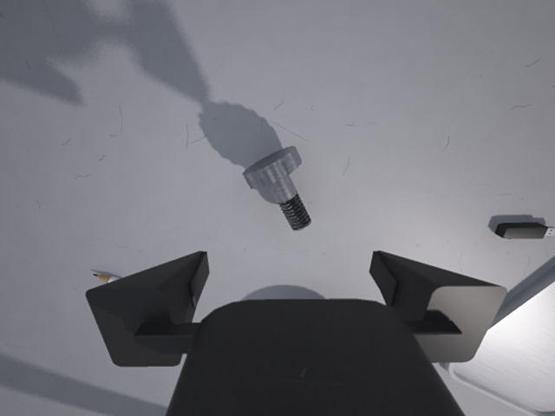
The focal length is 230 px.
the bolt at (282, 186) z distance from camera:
18 cm
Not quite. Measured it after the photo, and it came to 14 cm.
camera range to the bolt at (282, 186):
14 cm
